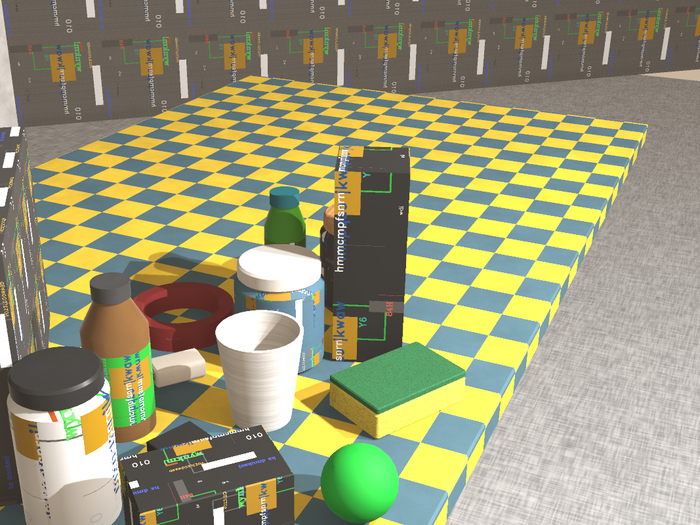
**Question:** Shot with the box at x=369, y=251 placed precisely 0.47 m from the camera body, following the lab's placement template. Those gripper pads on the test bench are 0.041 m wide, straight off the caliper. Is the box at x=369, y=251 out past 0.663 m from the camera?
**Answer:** Nope

